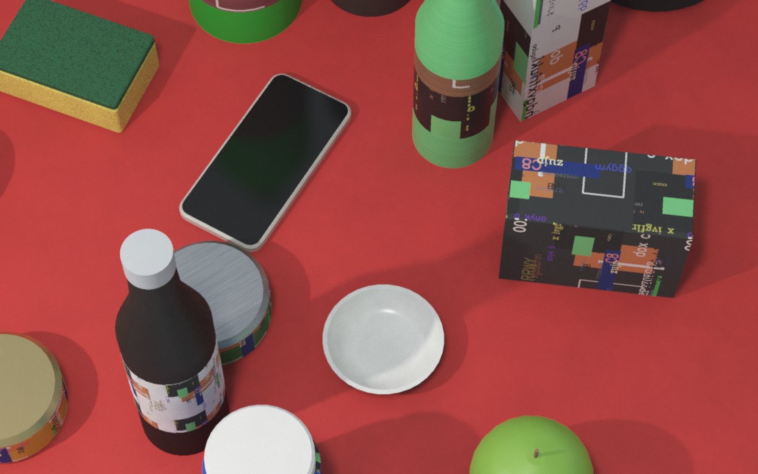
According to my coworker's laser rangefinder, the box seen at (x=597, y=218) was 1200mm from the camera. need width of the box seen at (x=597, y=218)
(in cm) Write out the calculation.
Depth = 120.0 cm, as given
Opposite edges: (505, 209), (692, 229)
Apparent size = √((692 − 505)² + (229 − 209)²) = 188 px
Focal length ≈ 1790 px
True size = depth × apparent size / focal length = 120.0 × 188 / 1790 = 12.6 cm
